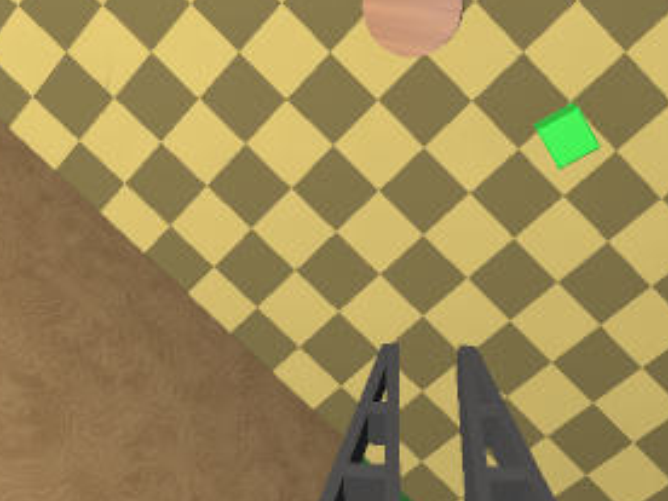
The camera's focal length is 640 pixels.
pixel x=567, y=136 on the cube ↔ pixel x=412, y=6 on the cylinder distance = 9.6 cm
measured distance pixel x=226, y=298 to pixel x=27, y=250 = 46.1 cm
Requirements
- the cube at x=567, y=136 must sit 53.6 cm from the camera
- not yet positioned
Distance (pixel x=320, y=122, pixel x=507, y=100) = 9.9 cm
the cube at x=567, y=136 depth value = 29.6 cm
